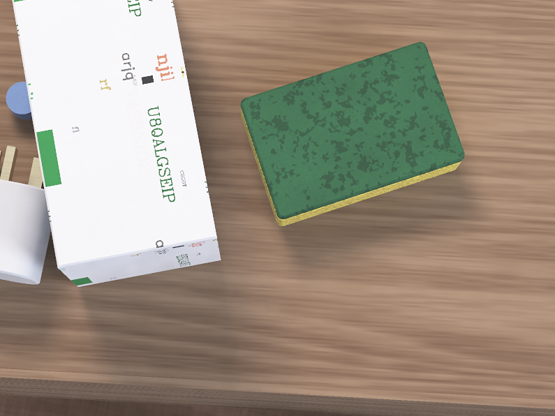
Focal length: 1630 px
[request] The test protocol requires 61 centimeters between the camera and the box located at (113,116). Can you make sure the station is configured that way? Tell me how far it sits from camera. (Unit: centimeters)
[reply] 69.1 centimeters.
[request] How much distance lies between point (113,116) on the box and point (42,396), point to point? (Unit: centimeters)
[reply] 39.7 centimeters.
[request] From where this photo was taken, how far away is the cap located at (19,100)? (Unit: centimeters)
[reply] 76.2 centimeters.
